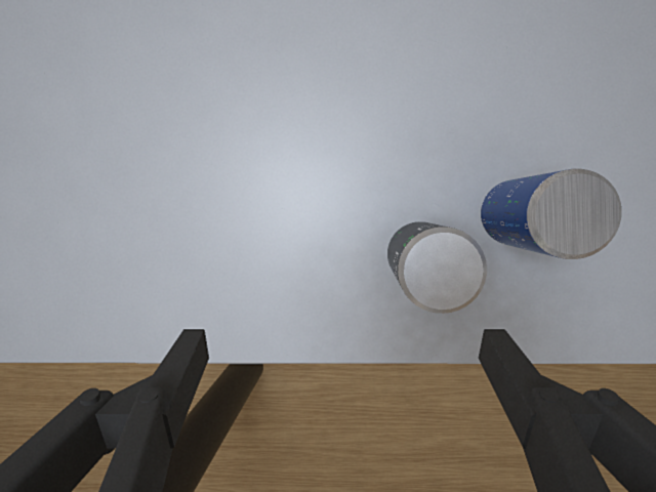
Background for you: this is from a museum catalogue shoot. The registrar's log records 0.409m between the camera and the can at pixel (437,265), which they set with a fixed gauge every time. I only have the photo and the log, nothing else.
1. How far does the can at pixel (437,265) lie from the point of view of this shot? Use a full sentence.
The range from the camera to the can at pixel (437,265) is 0.409m.
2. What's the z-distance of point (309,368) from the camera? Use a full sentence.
Measured from the camera, point (309,368) is 1.527m away.
